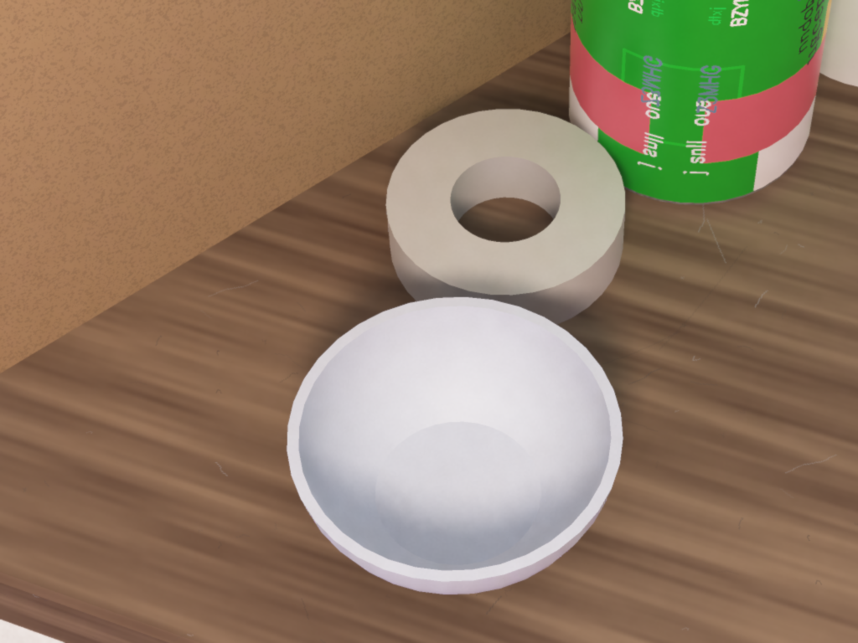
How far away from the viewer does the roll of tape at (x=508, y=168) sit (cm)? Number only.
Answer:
59.2
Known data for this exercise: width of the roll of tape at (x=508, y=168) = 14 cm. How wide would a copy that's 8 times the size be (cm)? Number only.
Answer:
112
